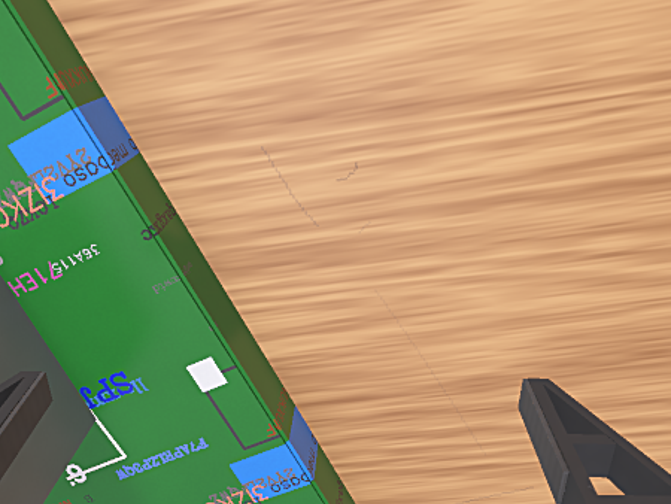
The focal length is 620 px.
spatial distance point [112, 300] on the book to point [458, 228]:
3.5 in.
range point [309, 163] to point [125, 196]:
1.7 in.
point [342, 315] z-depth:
6.7 in.
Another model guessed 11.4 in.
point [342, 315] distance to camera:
6.7 in.
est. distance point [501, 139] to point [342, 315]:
2.4 in.
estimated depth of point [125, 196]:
5.6 in.
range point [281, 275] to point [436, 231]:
1.7 in.
